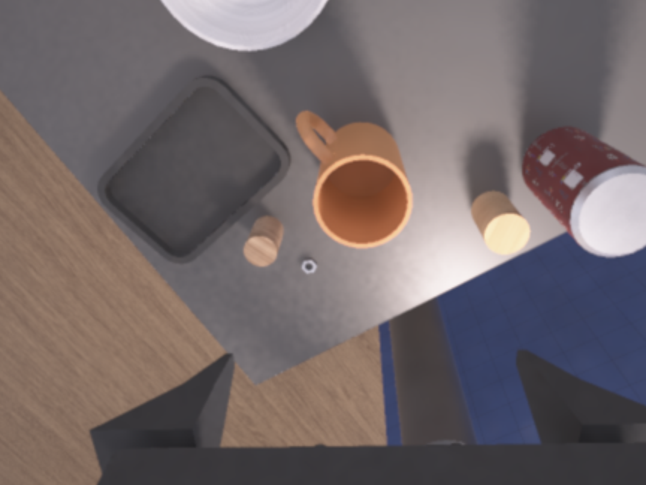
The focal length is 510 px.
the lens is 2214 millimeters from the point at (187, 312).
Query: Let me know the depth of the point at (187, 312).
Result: That's 2214 millimeters.
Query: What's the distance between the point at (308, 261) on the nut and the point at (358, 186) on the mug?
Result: 121 millimeters
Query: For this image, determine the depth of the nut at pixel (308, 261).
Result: Depth: 680 millimeters.
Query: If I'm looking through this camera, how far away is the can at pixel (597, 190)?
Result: 455 millimeters from the camera.
